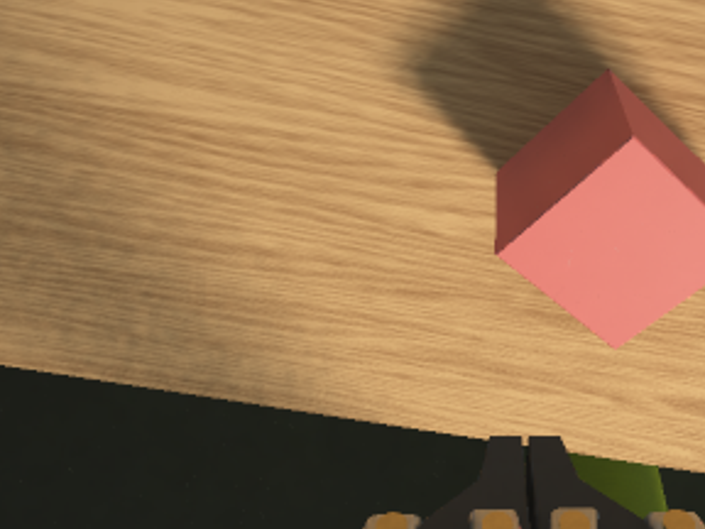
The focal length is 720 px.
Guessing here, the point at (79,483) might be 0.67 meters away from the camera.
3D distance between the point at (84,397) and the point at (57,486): 0.109 meters
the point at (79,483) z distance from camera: 0.742 meters
